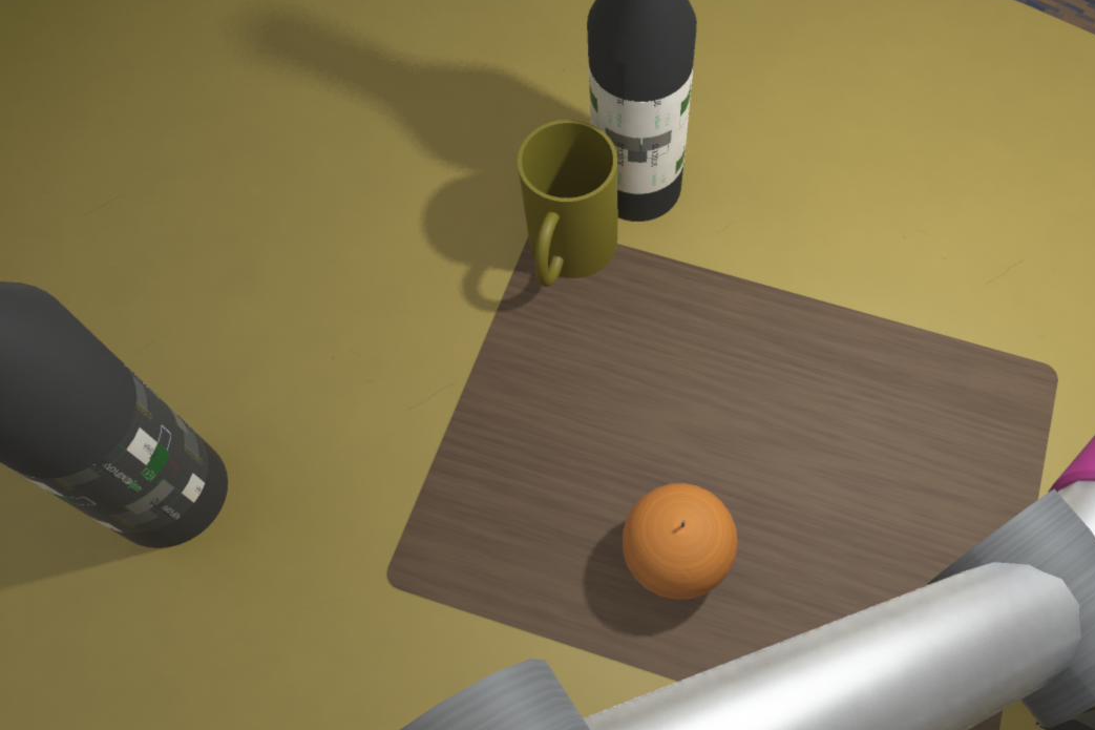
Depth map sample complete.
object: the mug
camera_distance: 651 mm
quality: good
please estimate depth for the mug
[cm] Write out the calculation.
Distance ~ 65.1 cm (given)
So the depth is 65.1 cm.
